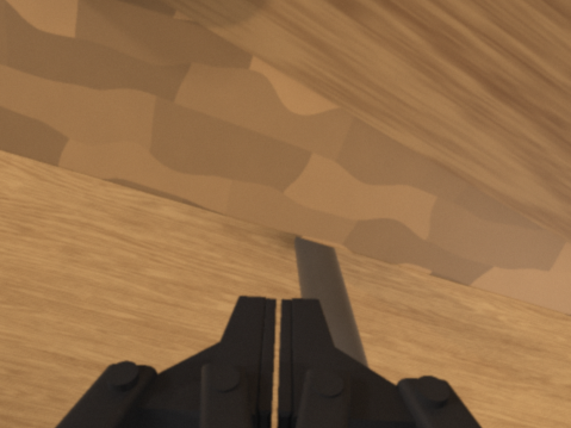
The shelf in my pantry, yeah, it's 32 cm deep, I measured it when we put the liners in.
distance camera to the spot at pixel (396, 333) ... 113 cm
